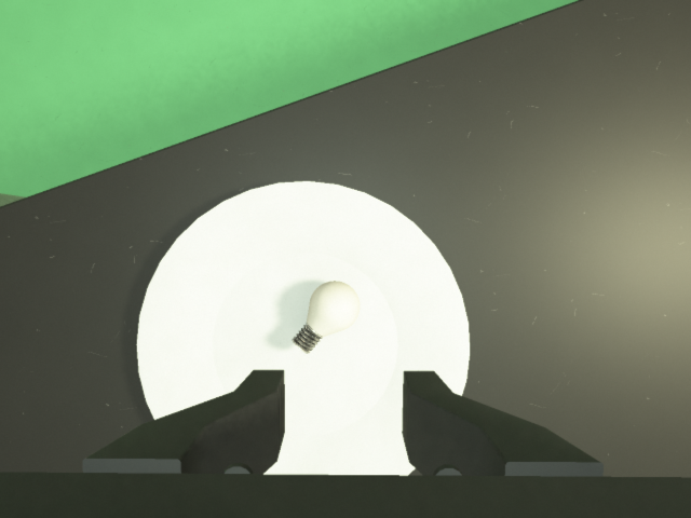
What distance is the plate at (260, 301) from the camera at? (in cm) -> 37.3
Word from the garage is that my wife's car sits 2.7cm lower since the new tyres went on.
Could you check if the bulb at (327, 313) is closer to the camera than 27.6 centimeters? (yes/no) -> No.
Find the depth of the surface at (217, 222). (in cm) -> 36
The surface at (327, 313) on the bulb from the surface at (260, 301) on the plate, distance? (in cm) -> 6.3
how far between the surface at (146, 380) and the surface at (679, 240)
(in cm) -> 41.7
